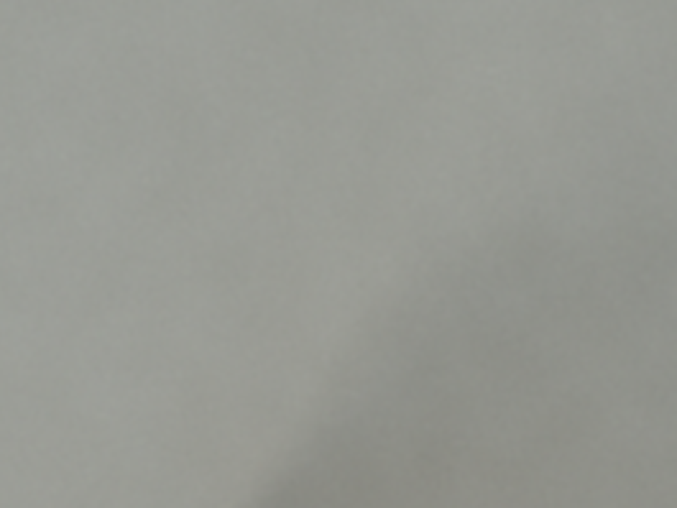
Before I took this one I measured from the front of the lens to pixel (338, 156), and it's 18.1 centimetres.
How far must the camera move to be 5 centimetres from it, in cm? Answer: 13.1 centimetres
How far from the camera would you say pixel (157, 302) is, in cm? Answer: around 18.2 centimetres
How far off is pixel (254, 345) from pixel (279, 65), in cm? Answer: around 4.1 centimetres
